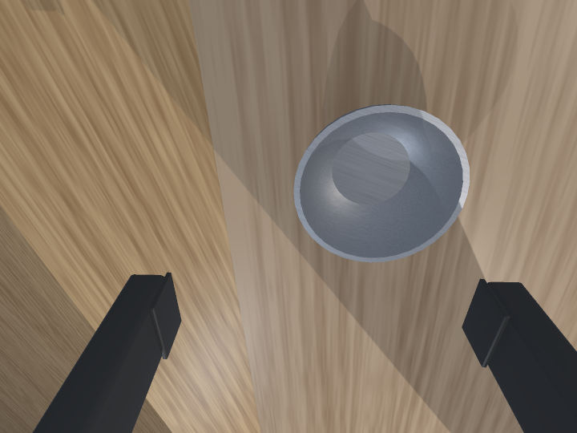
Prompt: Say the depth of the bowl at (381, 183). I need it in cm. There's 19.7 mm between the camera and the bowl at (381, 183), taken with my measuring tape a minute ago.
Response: About 19.7 centimeters, going by the photo. Is 19.7 mm a typo?

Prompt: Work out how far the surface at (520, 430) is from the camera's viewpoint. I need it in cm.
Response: Roughly 30.8 centimeters.

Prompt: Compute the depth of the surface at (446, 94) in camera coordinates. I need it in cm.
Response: Roughly 17.6 centimeters.

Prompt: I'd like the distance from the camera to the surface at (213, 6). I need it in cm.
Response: Roughly 16.3 centimeters.

